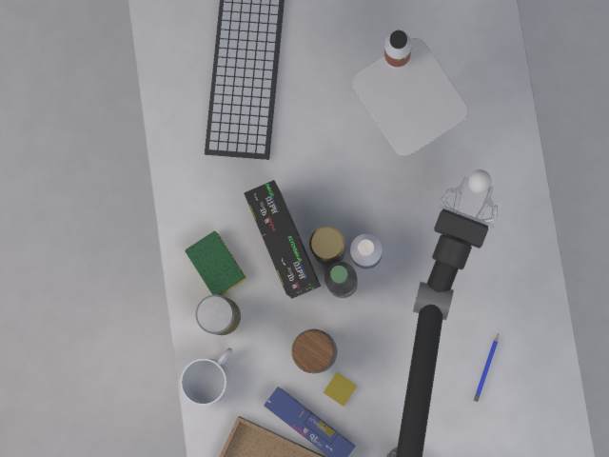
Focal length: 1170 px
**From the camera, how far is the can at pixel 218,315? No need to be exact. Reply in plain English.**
The can at pixel 218,315 sits 2.2 m from the camera.

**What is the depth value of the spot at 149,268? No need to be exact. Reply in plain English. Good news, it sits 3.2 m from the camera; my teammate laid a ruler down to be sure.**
The spot at 149,268 sits 3.2 m from the camera.

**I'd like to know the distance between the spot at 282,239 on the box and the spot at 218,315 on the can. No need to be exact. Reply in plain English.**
In the real scene, the spot at 282,239 on the box and the spot at 218,315 on the can are separated by 0.2 m, point to point.

